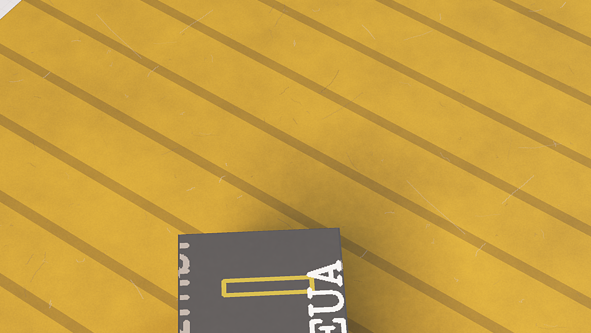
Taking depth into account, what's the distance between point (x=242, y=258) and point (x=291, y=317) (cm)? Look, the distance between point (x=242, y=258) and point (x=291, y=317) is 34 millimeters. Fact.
I get 3.4cm.
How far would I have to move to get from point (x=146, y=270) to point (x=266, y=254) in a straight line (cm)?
20.9cm
